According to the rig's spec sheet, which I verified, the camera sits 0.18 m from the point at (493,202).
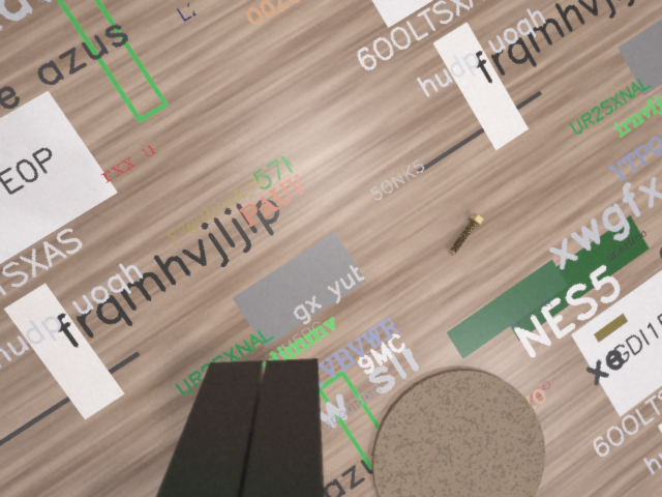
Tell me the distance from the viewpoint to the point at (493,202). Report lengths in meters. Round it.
It's 0.18 m.
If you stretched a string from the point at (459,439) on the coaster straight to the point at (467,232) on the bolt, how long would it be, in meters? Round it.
It comes to 0.09 m.
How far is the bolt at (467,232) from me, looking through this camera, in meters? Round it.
0.17 m from the camera.
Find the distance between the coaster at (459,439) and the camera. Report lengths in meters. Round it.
It's 0.18 m away.
